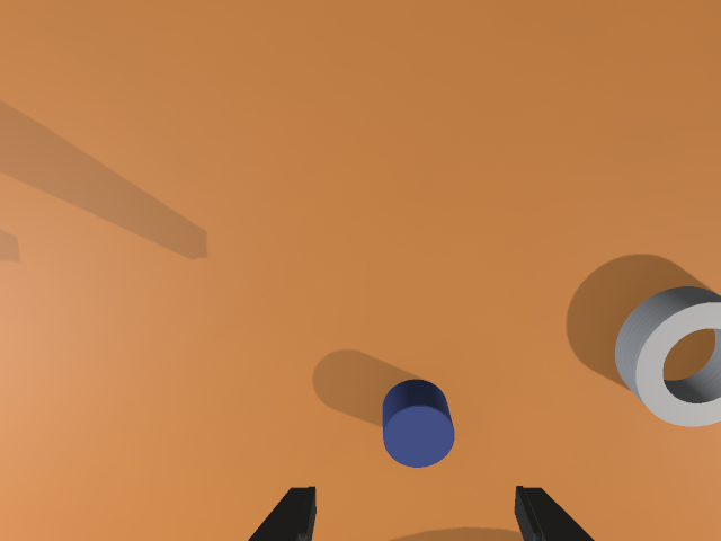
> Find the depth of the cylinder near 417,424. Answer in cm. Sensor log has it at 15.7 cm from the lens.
15.7 cm
